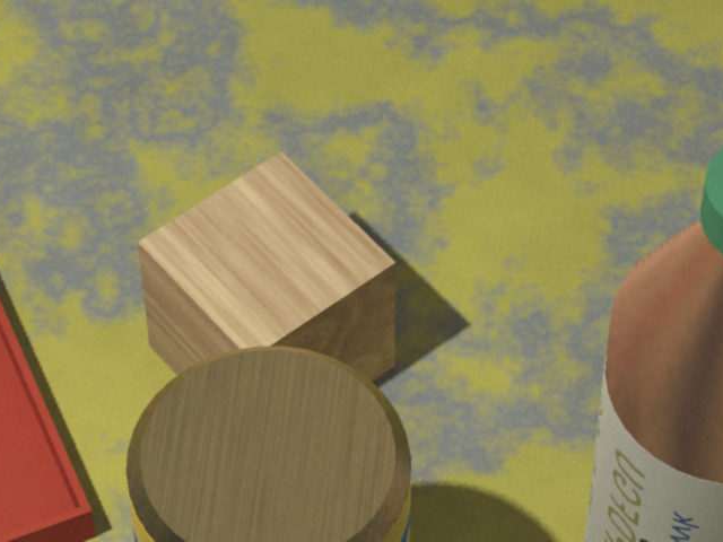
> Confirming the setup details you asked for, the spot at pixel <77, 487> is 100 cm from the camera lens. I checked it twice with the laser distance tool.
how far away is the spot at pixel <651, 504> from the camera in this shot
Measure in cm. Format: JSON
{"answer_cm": 88}
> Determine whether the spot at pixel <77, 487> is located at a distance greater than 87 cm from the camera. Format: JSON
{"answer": true}
